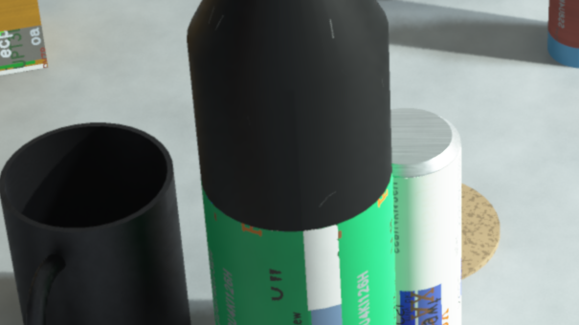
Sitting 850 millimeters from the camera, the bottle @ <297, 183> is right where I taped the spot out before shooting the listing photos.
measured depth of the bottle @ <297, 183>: 850 millimeters
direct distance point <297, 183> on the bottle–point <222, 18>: 80 millimeters
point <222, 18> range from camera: 826 millimeters
